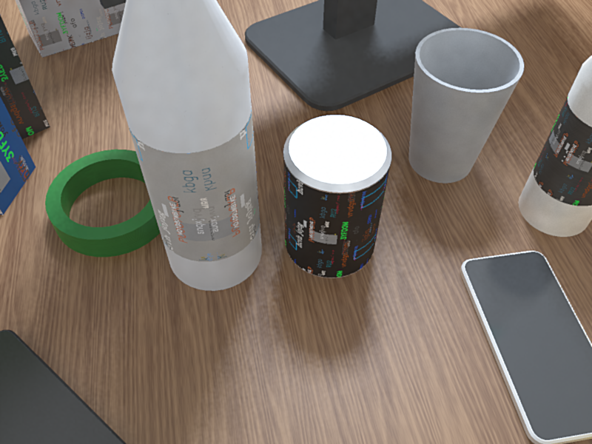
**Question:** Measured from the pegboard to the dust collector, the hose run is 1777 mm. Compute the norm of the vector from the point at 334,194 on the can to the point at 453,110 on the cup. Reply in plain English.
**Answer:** 138 mm or so.

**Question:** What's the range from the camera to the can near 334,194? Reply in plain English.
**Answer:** About 370 mm from the camera.

